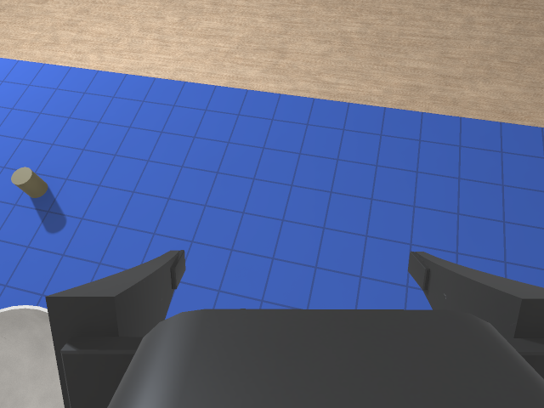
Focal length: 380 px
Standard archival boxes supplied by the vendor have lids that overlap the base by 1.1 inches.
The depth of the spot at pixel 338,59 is 74 inches.
